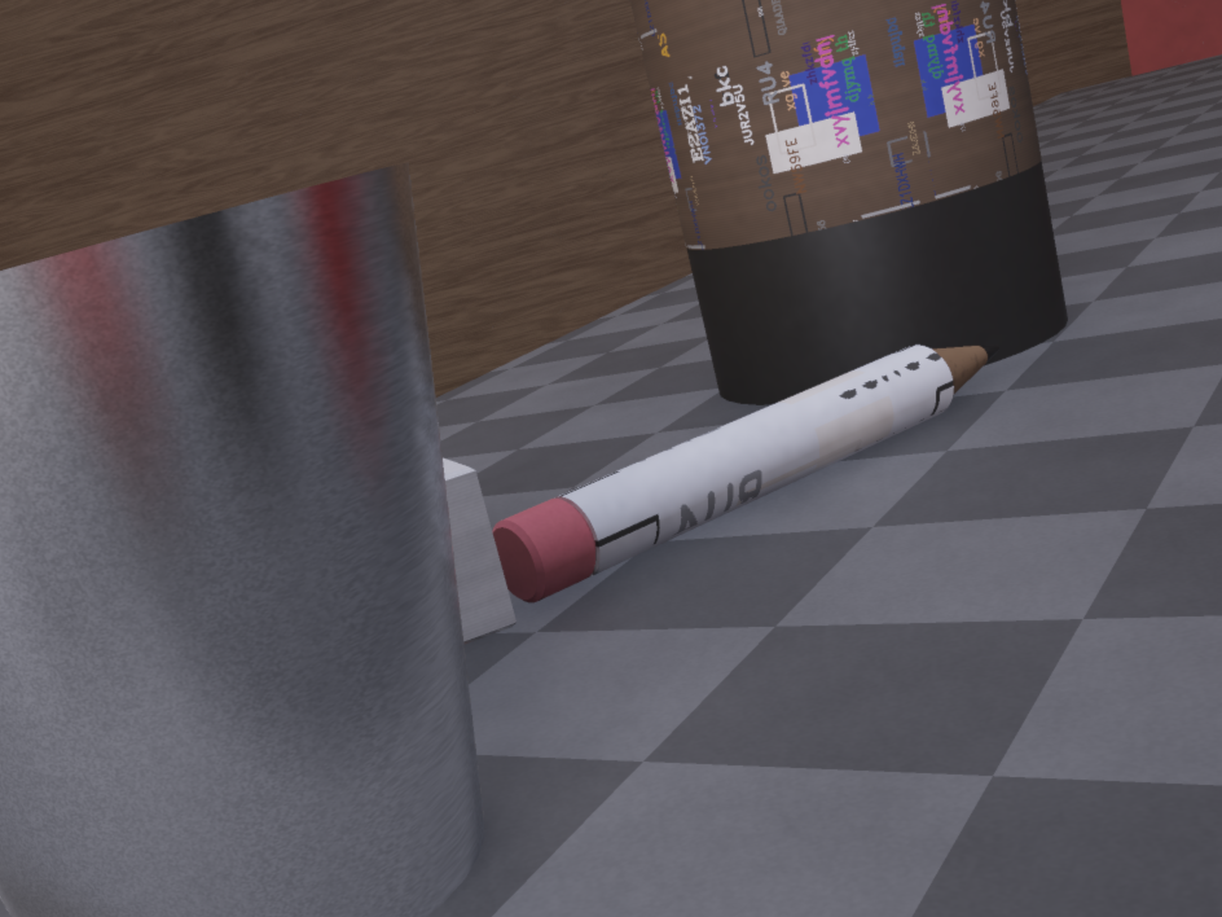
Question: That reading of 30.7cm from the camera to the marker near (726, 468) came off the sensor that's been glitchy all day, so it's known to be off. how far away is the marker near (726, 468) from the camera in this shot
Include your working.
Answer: Physical span ~ 1.5 cm
Endpoints: (733, 421), (764, 495)
Span in the image = sqrt((764 - 733)**2 + (495 - 421)**2) = 80 px
Focal length ~ 1430 px
Distance from the camera = focal length * physical span / span in the image = 1430 * 1.5 / 80 = 26.8 cm
